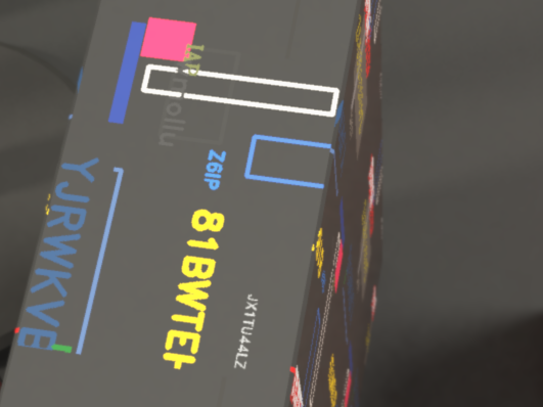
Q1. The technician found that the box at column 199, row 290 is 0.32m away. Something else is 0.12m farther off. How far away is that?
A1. 0.44m.

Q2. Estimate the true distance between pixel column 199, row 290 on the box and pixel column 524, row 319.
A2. 0.23m.

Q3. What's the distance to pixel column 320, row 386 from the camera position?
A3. 0.372m.

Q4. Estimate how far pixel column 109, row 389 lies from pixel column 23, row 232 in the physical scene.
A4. 0.232m.

